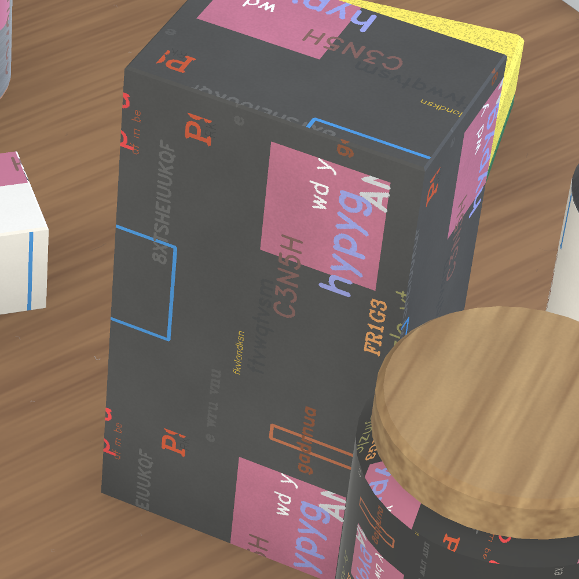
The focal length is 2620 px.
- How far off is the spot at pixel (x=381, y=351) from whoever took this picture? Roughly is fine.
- about 31 inches
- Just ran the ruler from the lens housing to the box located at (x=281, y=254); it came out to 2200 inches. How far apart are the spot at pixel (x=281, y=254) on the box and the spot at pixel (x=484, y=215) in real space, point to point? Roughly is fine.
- about 10 inches
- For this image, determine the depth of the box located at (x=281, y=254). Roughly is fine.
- About 31 inches, going by the photo. Is 2200 inches a typo?
